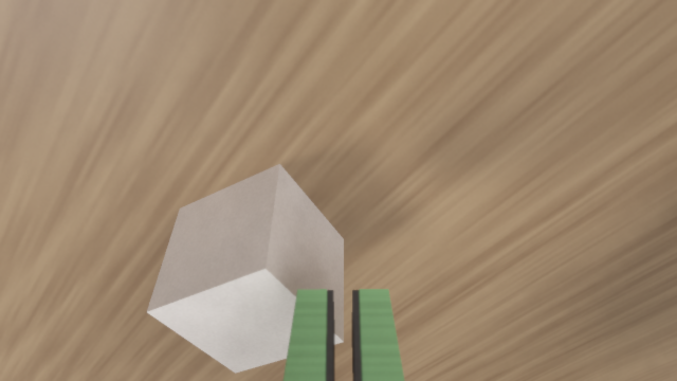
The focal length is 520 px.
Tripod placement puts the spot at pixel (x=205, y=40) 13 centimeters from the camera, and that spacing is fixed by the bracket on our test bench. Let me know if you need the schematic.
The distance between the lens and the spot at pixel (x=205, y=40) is 13 centimeters.
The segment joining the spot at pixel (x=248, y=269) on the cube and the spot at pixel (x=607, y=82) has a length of 10.6 centimeters.
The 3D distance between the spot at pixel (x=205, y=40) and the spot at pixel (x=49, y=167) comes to 7 centimeters.
